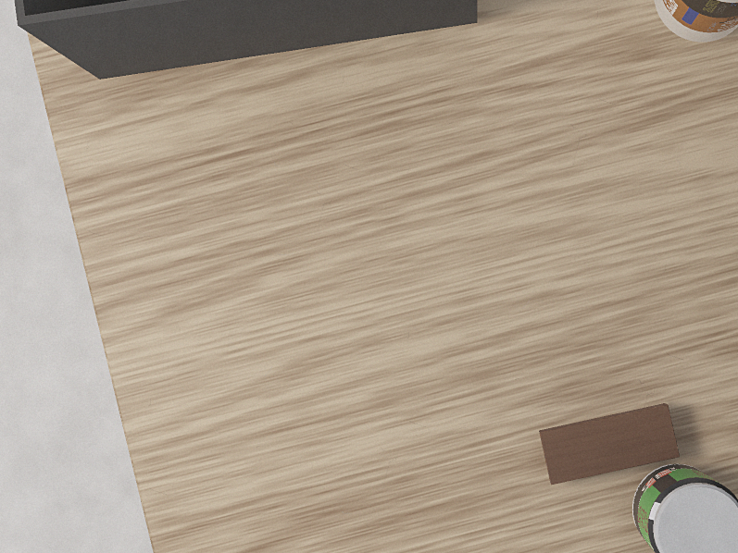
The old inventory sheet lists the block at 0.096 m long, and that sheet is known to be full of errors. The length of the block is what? roughly 0.1 m
